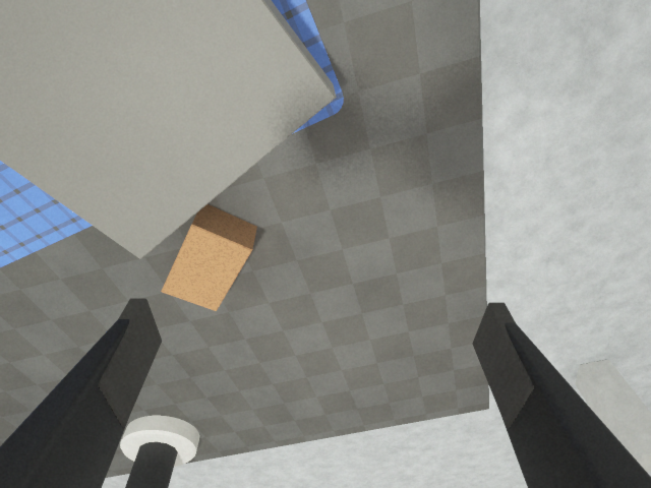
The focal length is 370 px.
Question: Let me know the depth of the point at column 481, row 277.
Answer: ~13.4 inches

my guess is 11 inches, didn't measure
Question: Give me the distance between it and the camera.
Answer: ~13.4 inches

